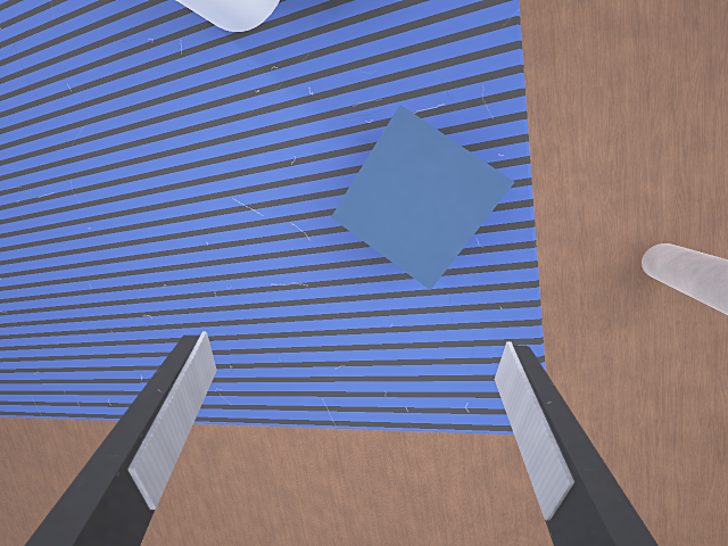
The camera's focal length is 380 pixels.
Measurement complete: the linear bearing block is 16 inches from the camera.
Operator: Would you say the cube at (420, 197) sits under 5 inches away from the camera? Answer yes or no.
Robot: no
